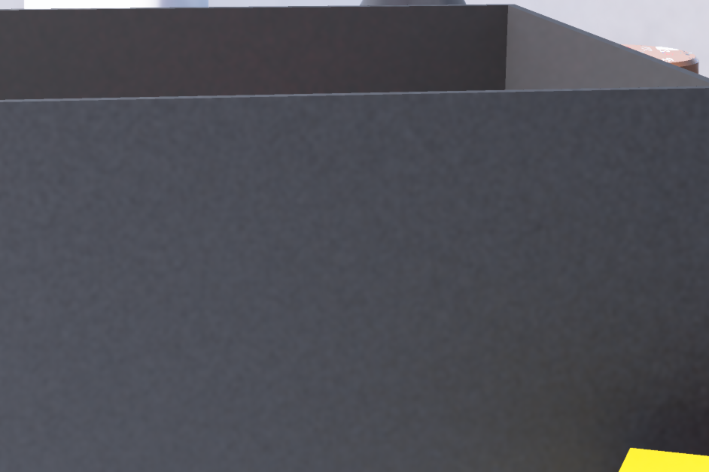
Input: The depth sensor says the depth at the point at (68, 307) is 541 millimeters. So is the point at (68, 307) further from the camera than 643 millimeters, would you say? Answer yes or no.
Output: no
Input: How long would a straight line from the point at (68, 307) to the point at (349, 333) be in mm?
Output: Straight line: 78 millimeters.
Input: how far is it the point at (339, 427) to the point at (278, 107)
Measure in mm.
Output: Straight line: 92 millimeters.
